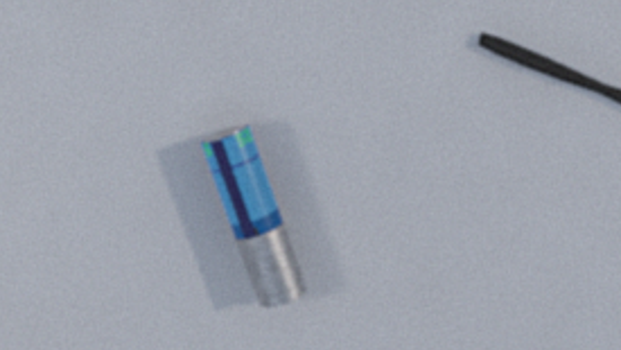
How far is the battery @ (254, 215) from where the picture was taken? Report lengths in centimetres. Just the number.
25
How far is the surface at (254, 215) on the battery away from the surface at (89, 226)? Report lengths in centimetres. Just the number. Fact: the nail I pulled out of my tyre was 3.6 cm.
4.9
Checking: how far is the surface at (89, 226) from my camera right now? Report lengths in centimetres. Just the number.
25.8
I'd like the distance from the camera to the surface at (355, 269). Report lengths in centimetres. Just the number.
27.2
